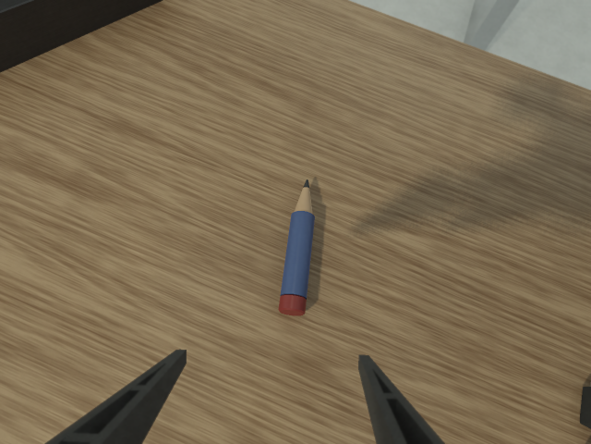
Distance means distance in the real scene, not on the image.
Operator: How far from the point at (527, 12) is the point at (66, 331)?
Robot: Roughly 2.595 metres in a straight line.
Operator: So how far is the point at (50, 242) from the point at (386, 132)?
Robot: Roughly 0.28 metres.
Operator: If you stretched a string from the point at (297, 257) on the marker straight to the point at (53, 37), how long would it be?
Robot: It comes to 0.292 metres.
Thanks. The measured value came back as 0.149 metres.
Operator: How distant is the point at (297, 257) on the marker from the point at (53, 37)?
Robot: I get 0.149 metres.
